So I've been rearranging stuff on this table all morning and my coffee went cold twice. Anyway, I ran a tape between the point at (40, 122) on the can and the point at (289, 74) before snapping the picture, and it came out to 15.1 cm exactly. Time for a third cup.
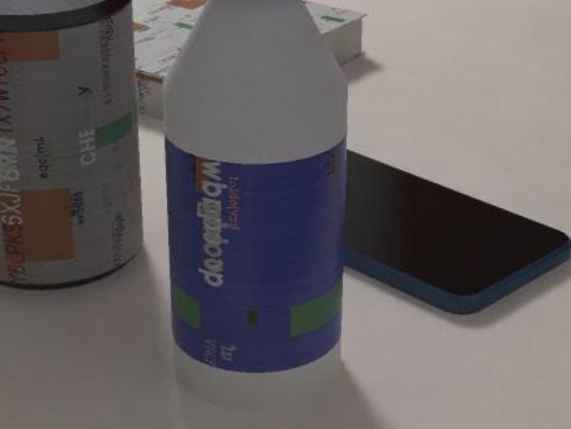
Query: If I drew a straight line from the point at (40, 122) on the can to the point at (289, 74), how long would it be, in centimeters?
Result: 15.1 cm
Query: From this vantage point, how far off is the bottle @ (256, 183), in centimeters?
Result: around 50.9 cm
